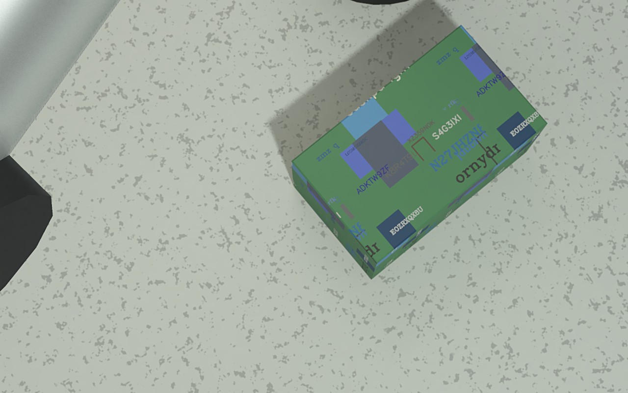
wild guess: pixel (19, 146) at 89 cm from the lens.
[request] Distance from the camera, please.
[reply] 75.6 cm
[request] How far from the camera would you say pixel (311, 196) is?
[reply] 71 cm
